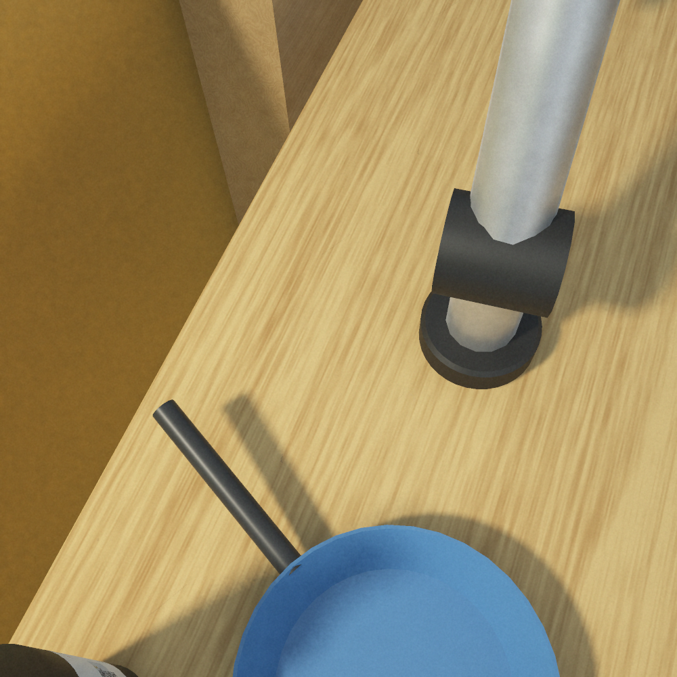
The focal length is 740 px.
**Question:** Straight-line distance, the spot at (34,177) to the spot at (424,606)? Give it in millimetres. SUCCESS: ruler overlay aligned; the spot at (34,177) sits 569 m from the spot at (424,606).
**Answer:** Roughly 569 mm. The 569 m figure must have the wrong number or unit.

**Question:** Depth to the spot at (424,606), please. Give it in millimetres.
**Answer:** approx. 601 mm

